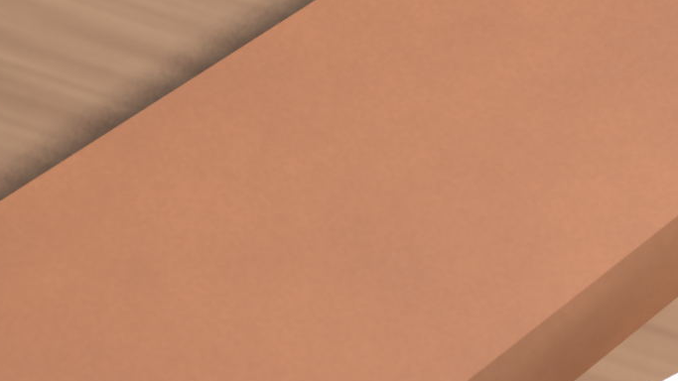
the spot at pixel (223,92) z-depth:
0.27 m.
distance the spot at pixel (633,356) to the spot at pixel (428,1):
0.06 m.
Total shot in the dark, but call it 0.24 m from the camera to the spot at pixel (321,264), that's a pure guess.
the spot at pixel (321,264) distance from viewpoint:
0.25 m.
